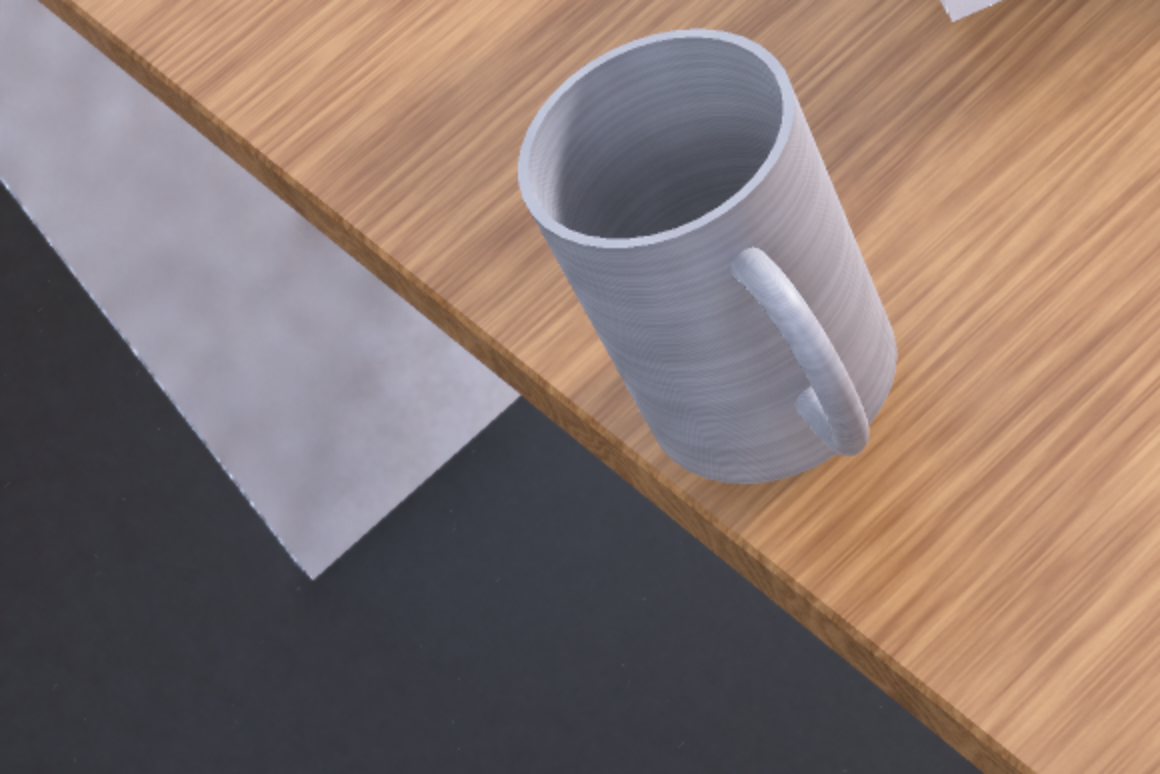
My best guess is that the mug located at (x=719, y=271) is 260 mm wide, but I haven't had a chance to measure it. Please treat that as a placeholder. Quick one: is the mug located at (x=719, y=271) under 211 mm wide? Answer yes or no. Yes.
